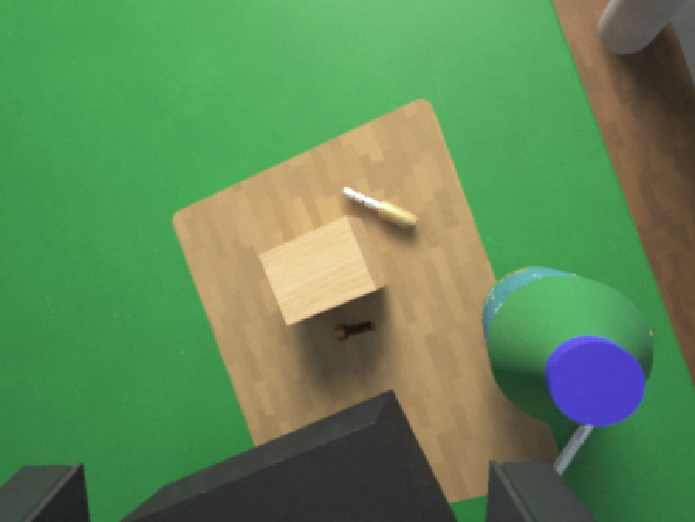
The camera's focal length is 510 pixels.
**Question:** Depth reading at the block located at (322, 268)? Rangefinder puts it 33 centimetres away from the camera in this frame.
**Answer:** 33 centimetres

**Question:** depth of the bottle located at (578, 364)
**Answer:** ~17.9 centimetres

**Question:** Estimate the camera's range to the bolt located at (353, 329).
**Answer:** ~36.7 centimetres

